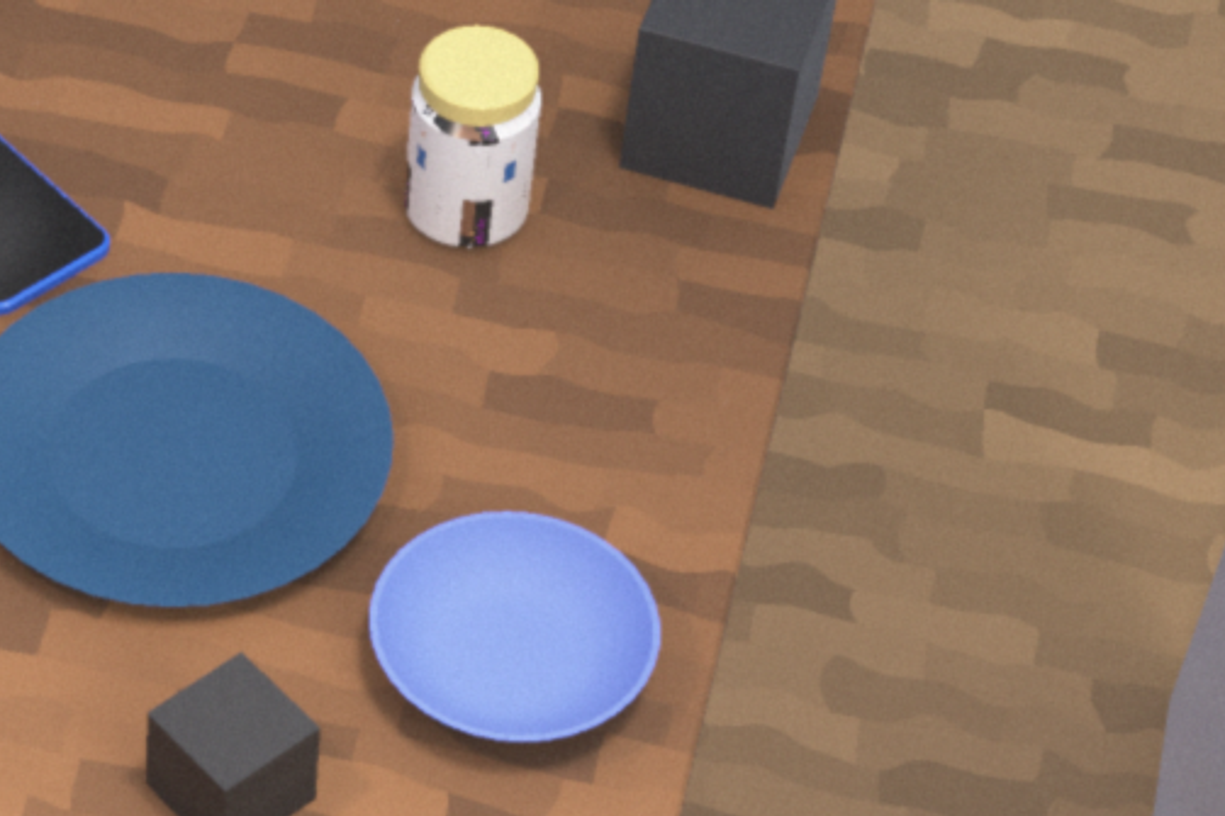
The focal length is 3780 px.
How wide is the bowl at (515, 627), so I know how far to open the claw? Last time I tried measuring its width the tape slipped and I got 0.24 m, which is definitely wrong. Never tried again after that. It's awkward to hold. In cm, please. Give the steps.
Depth ≈ 164.4 cm
Opposite edges: (371, 627), (658, 627)
Apparent size = 658 − 371 = 287 px
True size = depth × apparent size ÷ focal length = 164.4 × 287 ÷ 3780 = 12.5 cm
